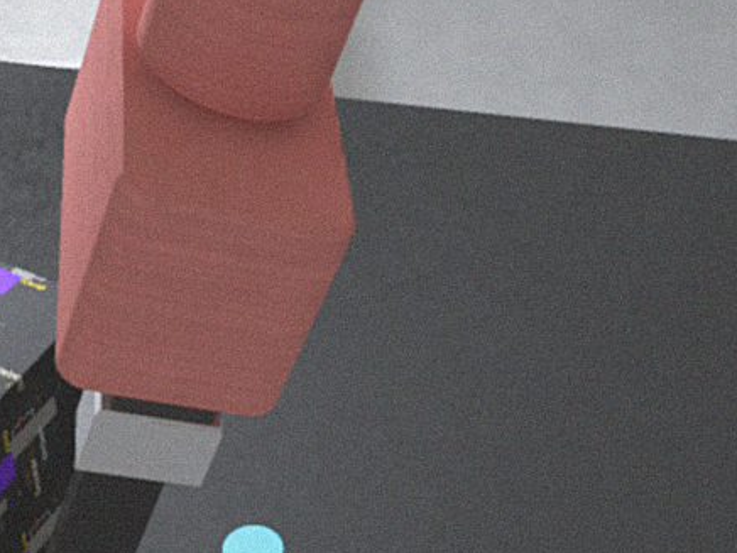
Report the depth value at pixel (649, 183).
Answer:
113.6 cm
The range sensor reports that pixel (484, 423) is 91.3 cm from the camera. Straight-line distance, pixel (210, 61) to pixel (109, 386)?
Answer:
7.2 cm
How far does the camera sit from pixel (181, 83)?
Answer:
32.1 cm
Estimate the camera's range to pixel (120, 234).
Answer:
30.5 cm
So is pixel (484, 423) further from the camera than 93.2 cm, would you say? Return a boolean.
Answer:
false
